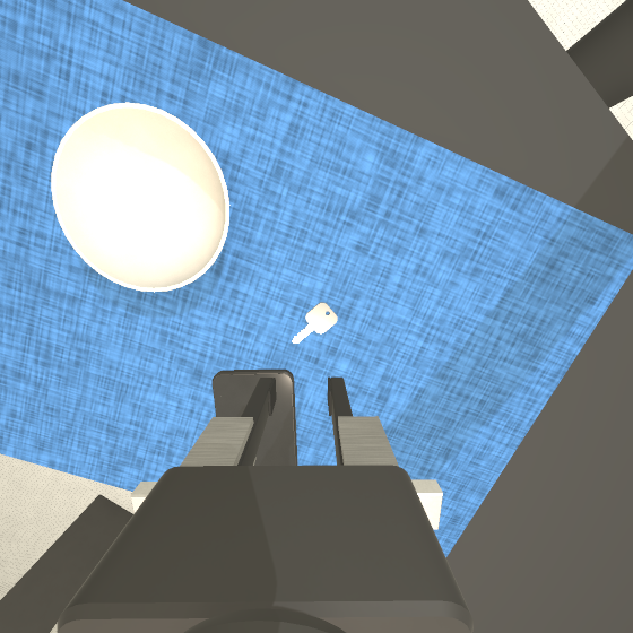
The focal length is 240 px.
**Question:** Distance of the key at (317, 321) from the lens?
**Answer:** 0.216 metres

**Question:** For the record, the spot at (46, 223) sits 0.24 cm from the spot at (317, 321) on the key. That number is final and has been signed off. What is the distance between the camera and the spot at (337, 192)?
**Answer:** 0.197 metres

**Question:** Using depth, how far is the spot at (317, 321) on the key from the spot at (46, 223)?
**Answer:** That 0.24 cm doesn't fit this picture. I'd estimate 0.24 metres.

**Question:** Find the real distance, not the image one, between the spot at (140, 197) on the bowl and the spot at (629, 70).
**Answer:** 0.492 metres

